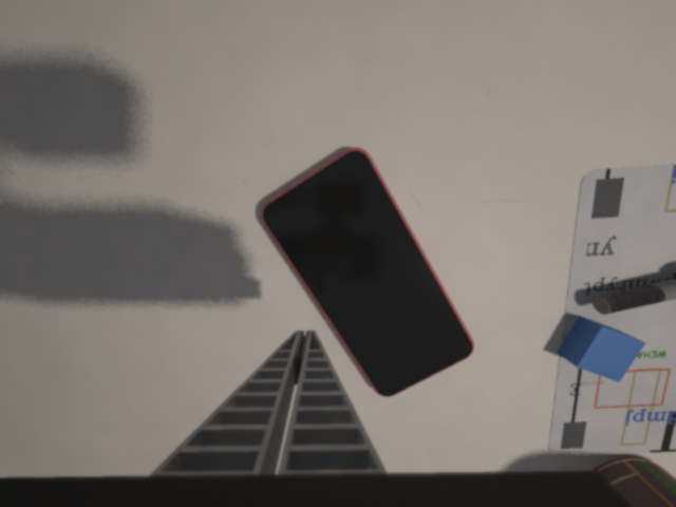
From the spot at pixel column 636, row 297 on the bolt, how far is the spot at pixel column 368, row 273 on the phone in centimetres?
16.6
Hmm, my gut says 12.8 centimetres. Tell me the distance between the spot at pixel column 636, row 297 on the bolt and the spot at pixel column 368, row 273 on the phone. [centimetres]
16.6
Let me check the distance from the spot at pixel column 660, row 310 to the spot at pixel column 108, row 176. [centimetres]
37.4
